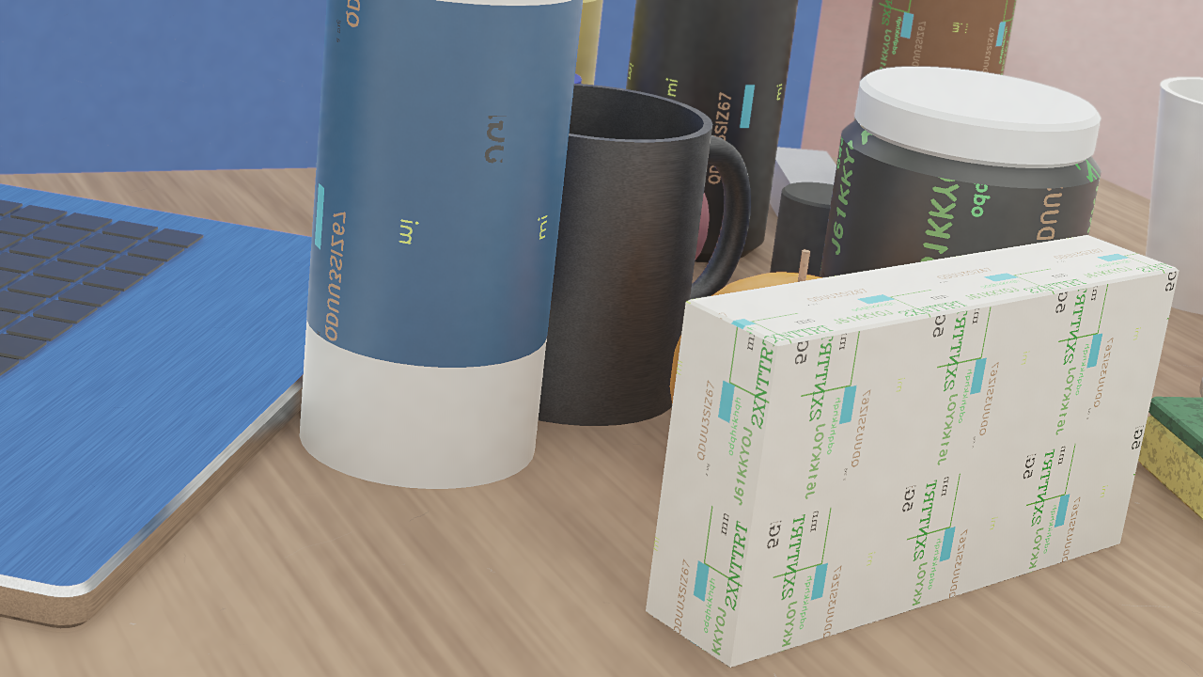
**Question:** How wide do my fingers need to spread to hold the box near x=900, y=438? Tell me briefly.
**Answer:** Edge to edge, the box near x=900, y=438 spans 98 millimetres.

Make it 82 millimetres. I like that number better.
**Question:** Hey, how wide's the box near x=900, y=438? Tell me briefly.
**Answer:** Edge to edge, the box near x=900, y=438 spans 98 millimetres.

